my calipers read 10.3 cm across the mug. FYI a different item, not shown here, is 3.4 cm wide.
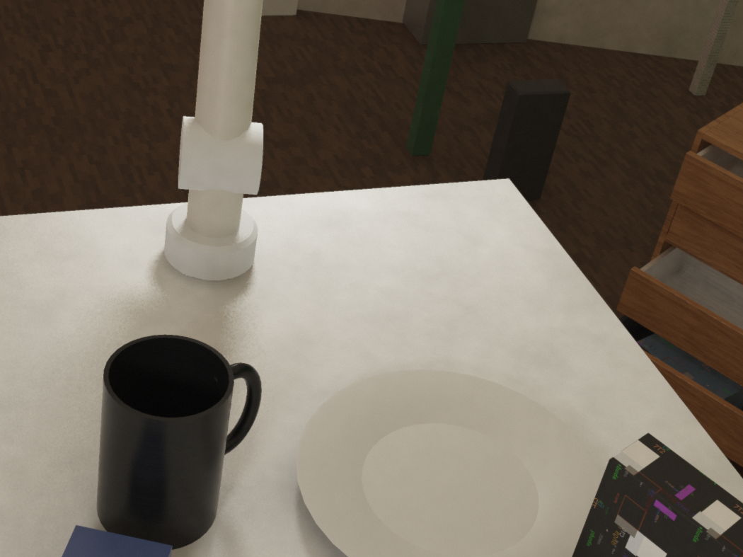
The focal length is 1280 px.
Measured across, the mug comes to 10.3 cm.
